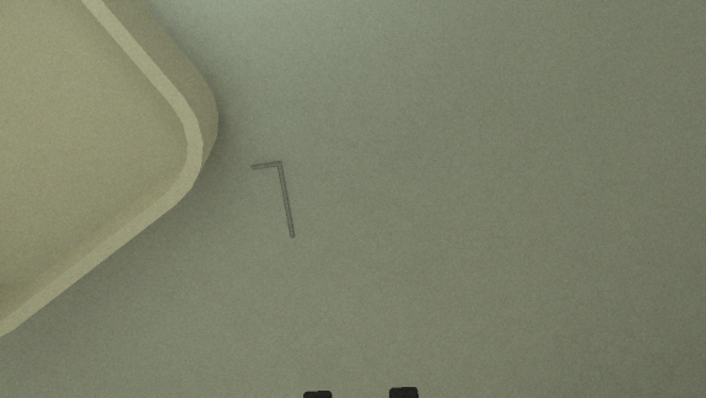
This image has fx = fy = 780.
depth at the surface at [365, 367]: 527 mm
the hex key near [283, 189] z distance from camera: 482 mm
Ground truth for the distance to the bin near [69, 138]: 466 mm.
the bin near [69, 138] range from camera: 466 mm
